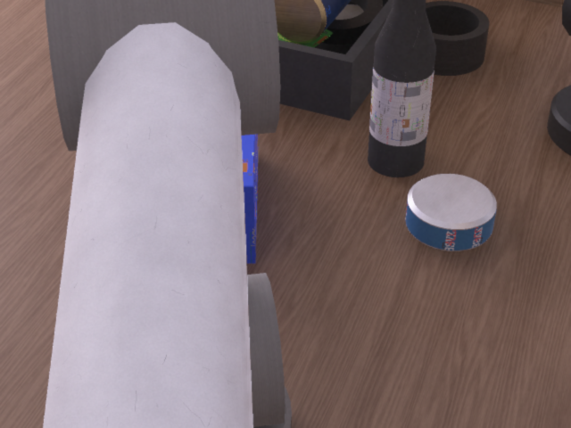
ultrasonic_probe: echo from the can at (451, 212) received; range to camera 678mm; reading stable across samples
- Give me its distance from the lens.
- 678mm
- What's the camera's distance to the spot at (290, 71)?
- about 806mm
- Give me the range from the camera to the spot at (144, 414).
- about 261mm
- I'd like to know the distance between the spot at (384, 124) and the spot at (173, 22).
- about 367mm
